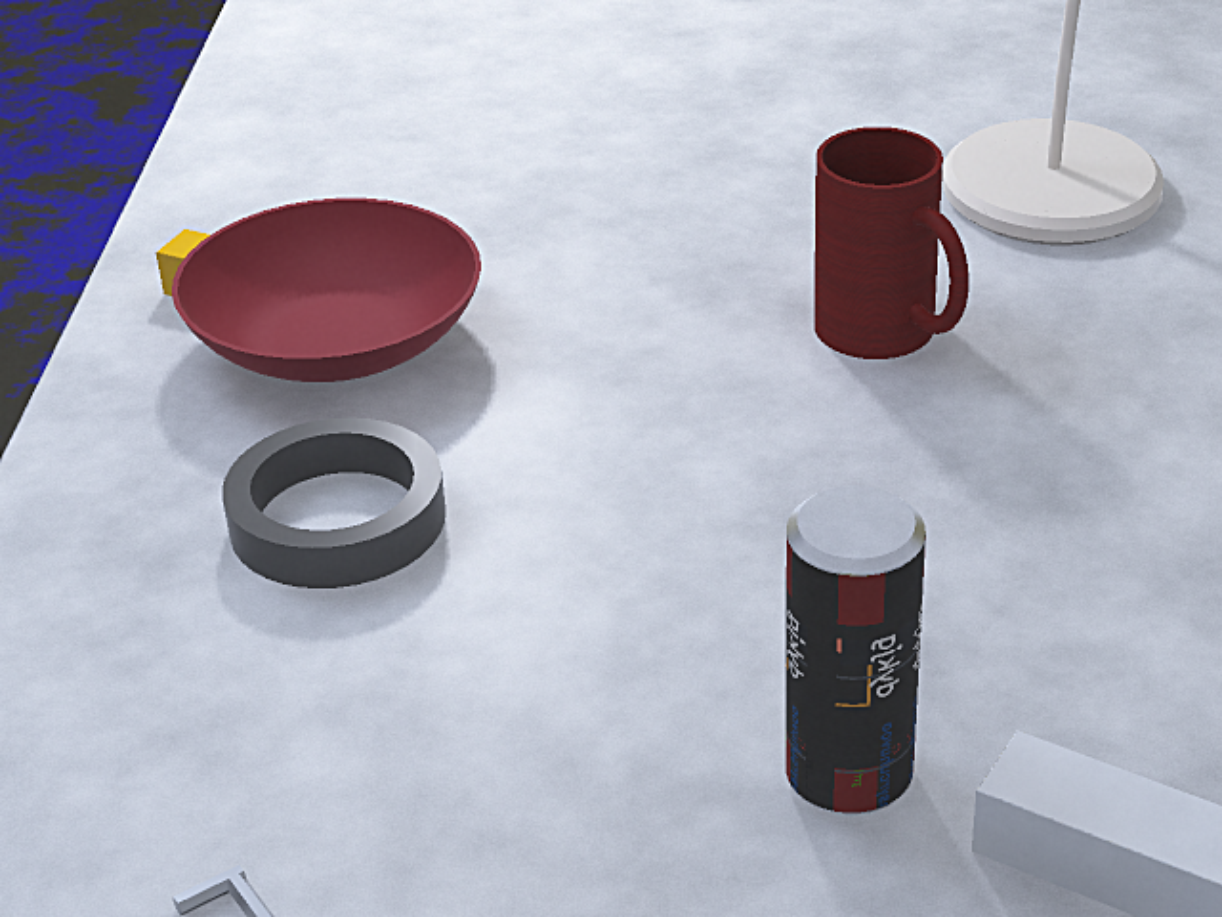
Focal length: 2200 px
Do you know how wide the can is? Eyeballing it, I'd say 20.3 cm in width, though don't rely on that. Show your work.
Depth: about 85.4 cm
Endpoints: (788, 648), (919, 650)
Size in pixels = sqrt((919 - 788)^2 + (650 - 648)^2) = 131 px
Real size = depth * size in pixels / focal length = 85.4 * 131 / 2200 = 5.1 cm
